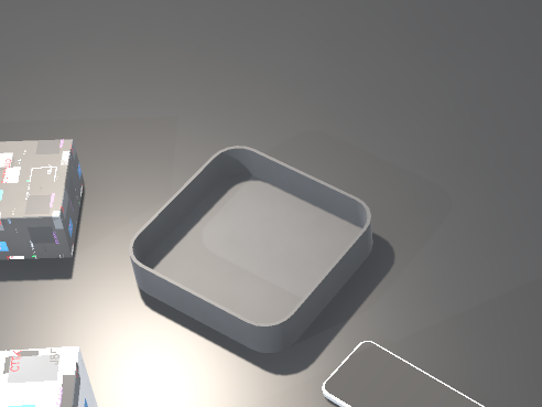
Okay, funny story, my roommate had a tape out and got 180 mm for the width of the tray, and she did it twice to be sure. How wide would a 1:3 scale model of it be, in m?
0.06 meters.

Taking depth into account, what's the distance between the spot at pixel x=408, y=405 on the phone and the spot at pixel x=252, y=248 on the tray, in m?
0.23 meters.

